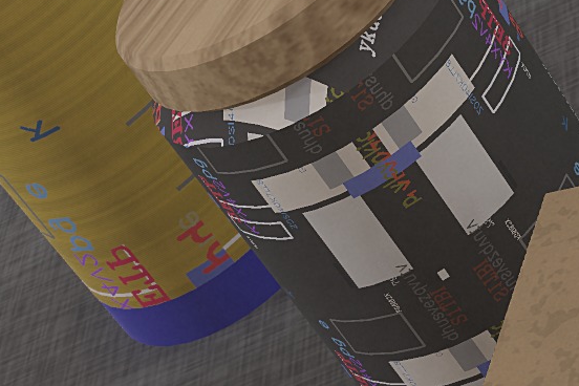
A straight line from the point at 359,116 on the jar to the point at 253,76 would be 2.2 cm long.
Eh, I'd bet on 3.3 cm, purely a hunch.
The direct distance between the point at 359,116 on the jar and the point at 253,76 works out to 2.2 cm.
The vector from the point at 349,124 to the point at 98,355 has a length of 18.7 cm.
